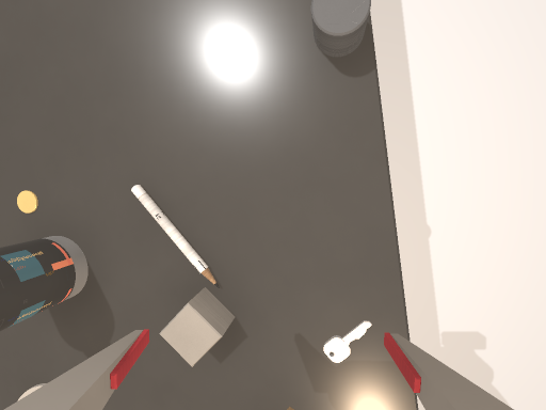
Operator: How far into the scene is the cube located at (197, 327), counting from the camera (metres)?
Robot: 0.244 metres
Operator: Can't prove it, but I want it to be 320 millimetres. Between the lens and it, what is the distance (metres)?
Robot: 0.244 metres
